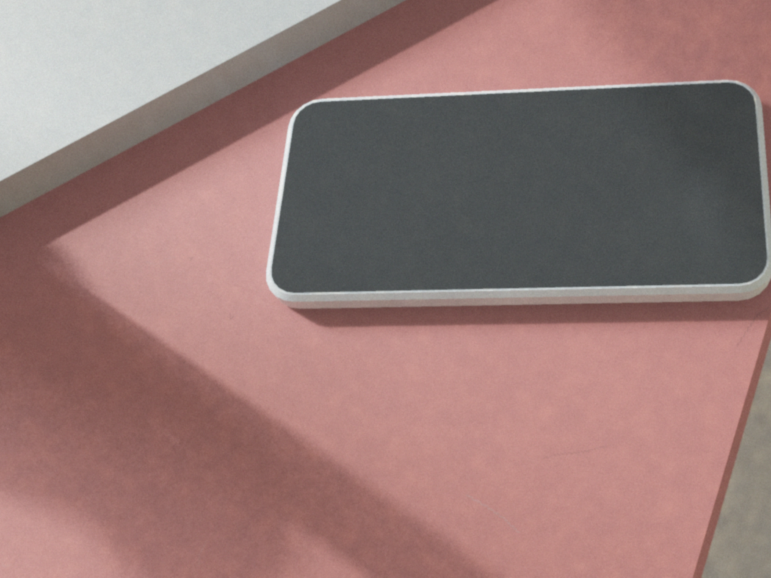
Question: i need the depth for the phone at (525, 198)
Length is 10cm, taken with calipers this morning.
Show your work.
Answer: True size = 10.0 cm (given)
Edge pixels: (277, 198), (768, 189)
Size in pixels = sqrt((768 - 277)^2 + (198 - 189)^2) = 491 px
Focal length ≈ 990 px
Depth = focal length * true size / size in pixels = 990 * 10.0 / 491 = 20.2 cm
